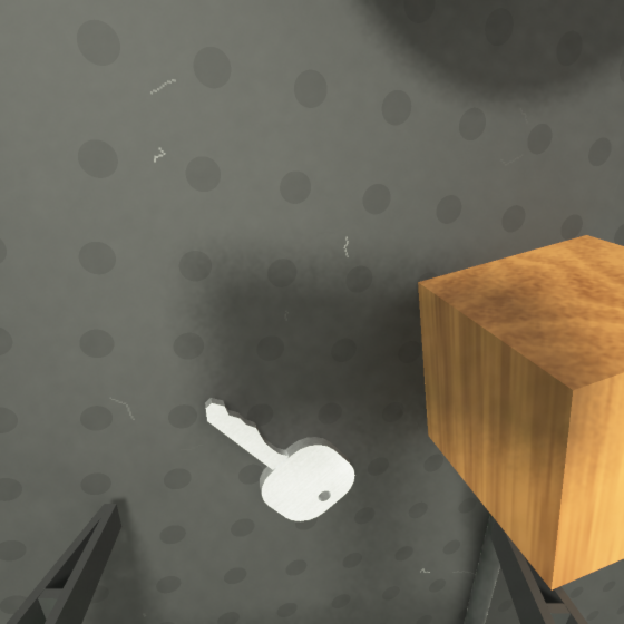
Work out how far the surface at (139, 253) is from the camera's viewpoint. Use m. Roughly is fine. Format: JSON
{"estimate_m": 0.1}
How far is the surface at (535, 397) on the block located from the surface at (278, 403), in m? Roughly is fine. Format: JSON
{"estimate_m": 0.06}
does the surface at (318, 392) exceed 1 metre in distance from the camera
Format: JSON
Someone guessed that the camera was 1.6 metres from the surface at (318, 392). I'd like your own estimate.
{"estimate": false}
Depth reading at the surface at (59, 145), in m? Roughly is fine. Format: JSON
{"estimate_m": 0.09}
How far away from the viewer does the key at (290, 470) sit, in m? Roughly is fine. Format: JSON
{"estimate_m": 0.13}
